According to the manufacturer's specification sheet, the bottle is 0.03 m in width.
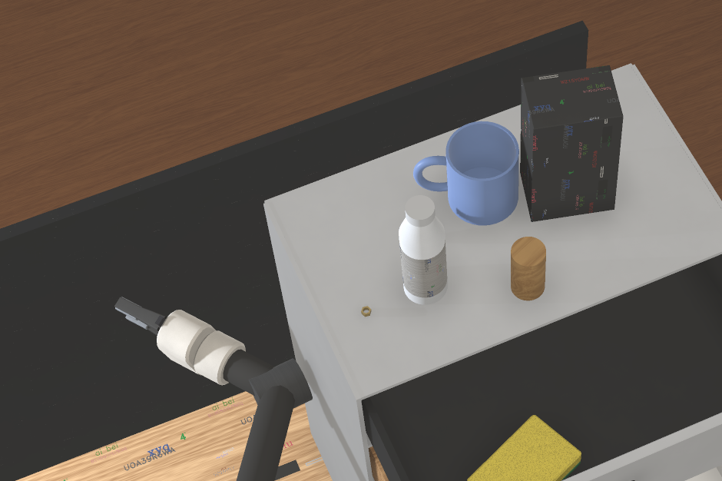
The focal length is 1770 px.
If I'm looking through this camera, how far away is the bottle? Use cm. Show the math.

Actual span ≈ 3.0 cm, as given
Opposite edges: (400, 251), (445, 248)
Span in pixels = √((445 - 400)² + (251 - 248)²) = 45 px
Distance from the camera = focal length · actual span / span in pixels = 1770 · 3.0 / 45 = 118.0 cm
